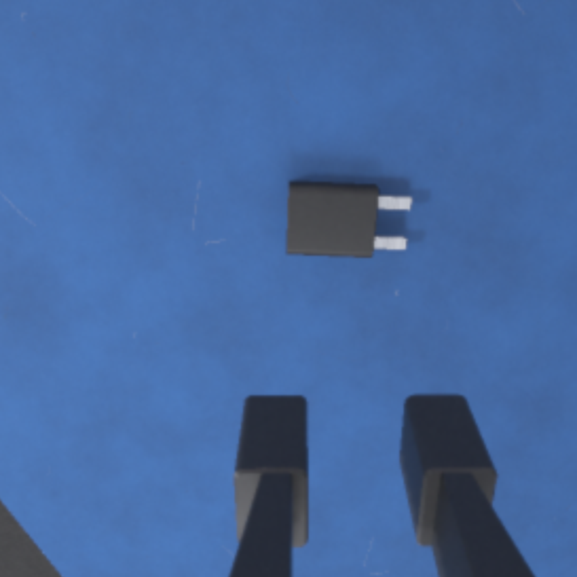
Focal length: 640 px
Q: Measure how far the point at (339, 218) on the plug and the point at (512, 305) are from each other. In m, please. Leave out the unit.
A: 0.118
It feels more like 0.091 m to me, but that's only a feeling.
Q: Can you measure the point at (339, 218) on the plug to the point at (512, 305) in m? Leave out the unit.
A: 0.118
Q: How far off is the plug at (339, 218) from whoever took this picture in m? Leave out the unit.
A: 0.338
